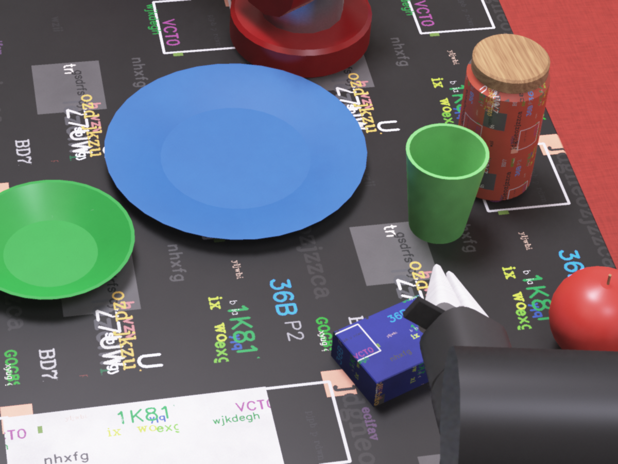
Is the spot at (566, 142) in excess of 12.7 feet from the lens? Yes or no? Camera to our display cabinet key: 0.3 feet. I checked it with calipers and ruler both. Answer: No.
